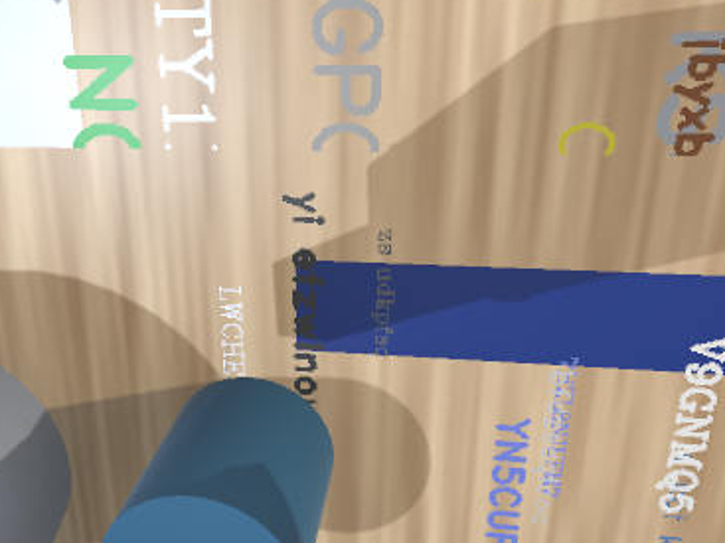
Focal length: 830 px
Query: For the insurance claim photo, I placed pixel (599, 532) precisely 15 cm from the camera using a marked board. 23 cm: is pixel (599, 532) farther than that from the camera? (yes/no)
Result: no
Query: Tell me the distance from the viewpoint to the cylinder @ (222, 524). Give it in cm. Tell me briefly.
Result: That's 11.2 cm.
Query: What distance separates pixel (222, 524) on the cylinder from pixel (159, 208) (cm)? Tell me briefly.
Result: I get 5.4 cm.
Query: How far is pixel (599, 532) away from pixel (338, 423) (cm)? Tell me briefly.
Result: I get 5 cm.
